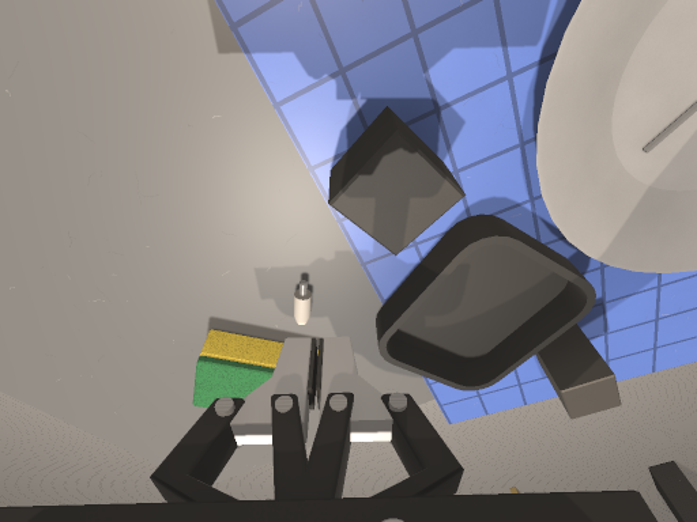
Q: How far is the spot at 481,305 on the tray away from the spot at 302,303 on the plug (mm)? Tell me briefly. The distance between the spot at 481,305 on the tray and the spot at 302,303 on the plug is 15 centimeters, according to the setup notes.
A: Straight line: 150 mm.
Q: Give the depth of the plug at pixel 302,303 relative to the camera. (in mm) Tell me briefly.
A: The camera is 283 mm from the plug at pixel 302,303.
